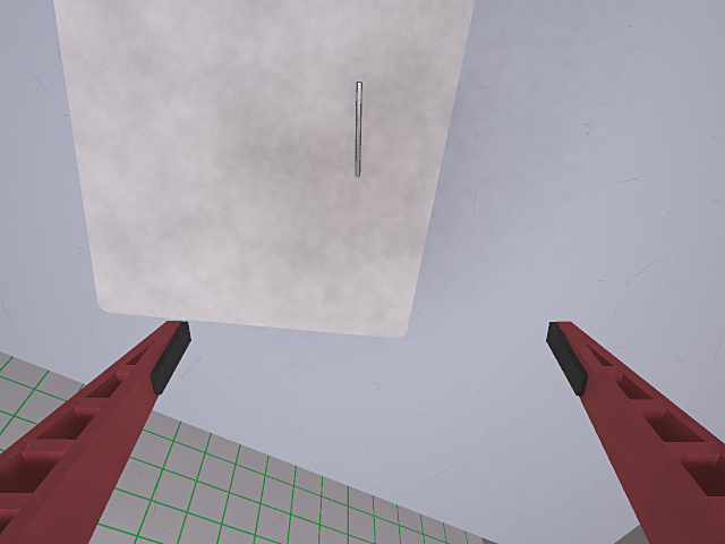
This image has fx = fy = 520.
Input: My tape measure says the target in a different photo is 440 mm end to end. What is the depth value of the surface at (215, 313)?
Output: approx. 468 mm
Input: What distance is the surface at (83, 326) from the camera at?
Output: approx. 472 mm
